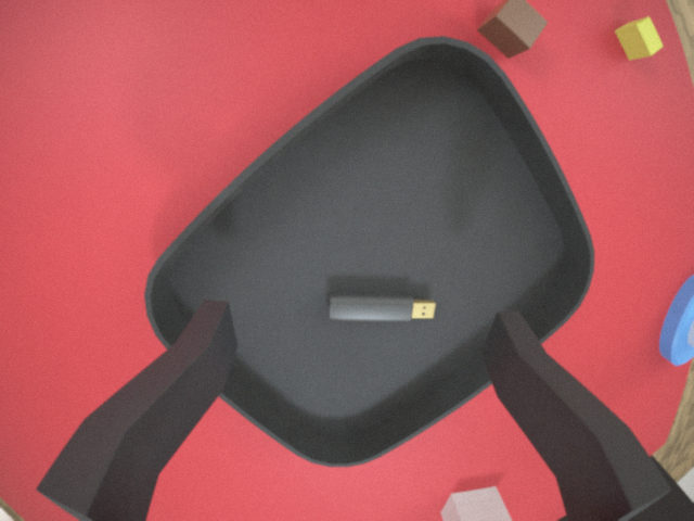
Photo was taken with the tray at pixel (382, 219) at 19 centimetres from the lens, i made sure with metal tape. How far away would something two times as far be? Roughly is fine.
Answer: 38 centimetres
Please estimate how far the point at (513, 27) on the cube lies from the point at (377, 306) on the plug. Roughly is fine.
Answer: About 18 centimetres
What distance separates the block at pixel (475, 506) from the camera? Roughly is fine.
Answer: About 26 centimetres
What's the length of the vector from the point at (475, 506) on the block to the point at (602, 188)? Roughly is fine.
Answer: About 32 centimetres
